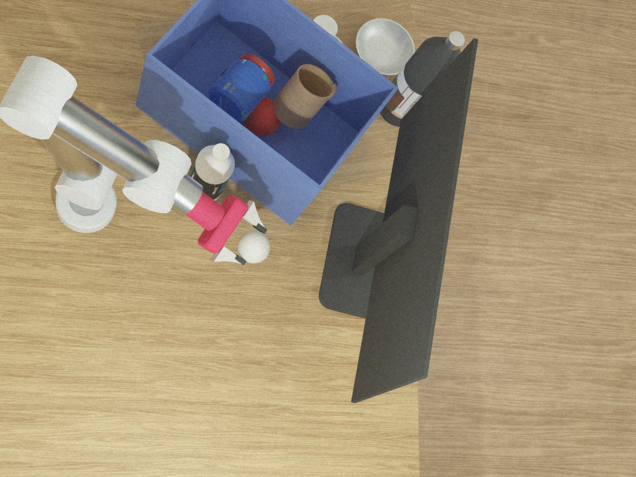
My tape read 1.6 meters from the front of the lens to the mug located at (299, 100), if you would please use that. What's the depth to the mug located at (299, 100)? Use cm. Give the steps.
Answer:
Depth = 160.0 cm (from the question)
There's nothing to calculate: the depth is 160.0 cm.
